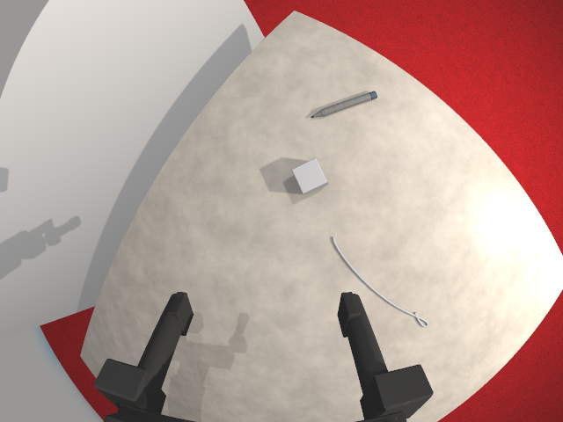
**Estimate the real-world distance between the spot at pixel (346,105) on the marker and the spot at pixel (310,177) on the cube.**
Approx. 0.15 meters.

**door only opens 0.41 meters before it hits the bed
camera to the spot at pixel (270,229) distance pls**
Approx. 0.45 meters.

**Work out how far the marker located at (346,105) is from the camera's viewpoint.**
Approx. 0.39 meters.

